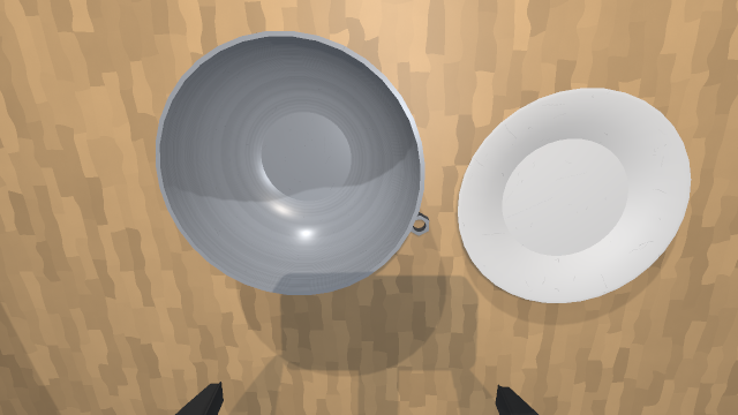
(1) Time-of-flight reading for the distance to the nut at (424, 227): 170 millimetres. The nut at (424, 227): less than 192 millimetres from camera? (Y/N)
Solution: Y
